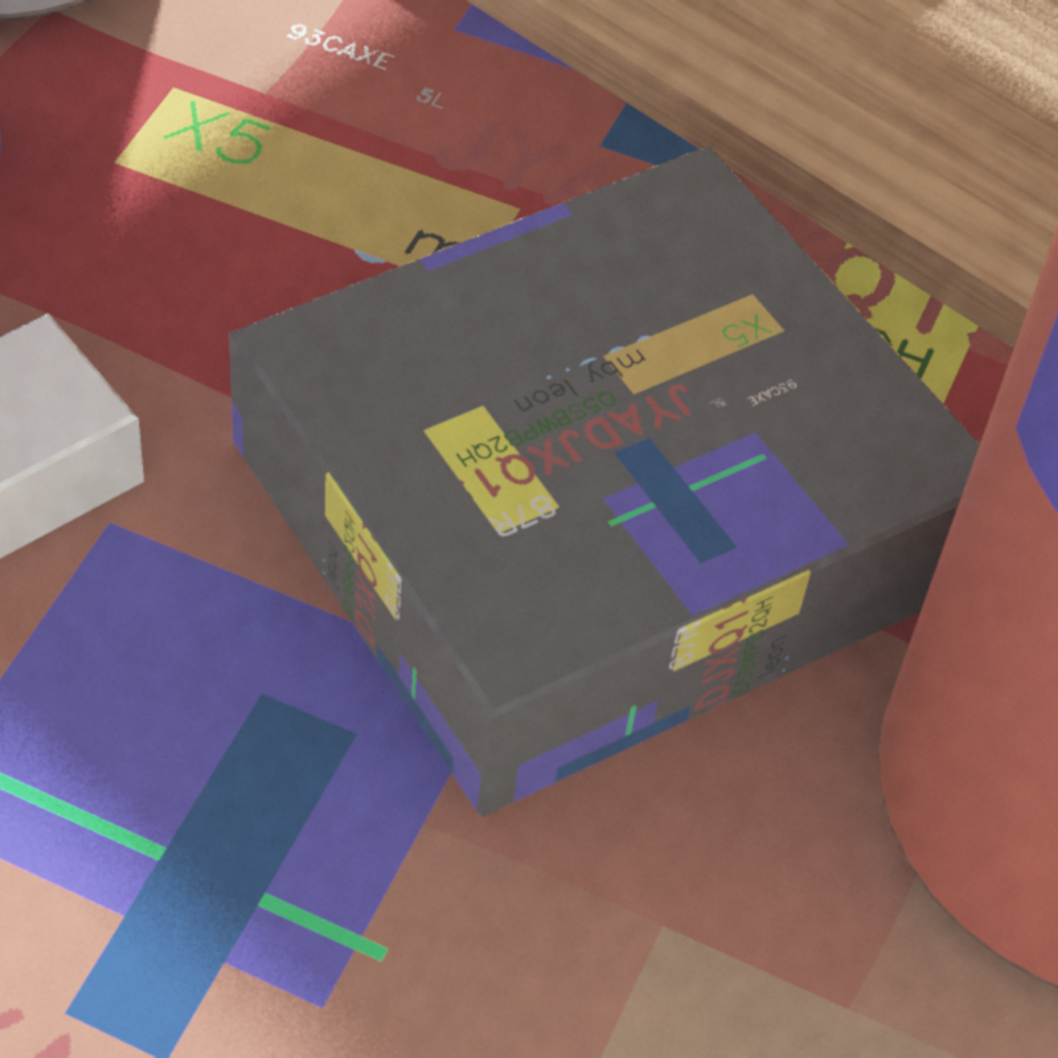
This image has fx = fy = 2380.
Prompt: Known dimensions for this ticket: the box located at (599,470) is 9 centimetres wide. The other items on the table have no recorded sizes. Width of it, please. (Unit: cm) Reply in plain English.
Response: The physical width of the box located at (599,470) comes out to 9 cm.

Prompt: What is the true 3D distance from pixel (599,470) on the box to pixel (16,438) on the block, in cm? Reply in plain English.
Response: Taking depth into account, pixel (599,470) on the box and pixel (16,438) on the block are 8.7 cm apart.

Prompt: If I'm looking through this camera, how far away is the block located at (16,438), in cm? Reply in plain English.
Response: Measured from the camera, the block located at (16,438) is 35.8 cm away.

